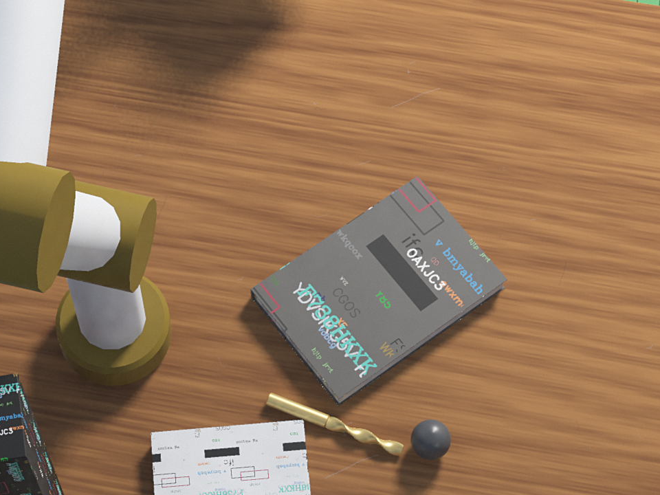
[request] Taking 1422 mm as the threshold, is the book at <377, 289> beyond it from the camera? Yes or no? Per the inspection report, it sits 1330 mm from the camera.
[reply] No
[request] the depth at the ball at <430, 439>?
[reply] 1268 mm
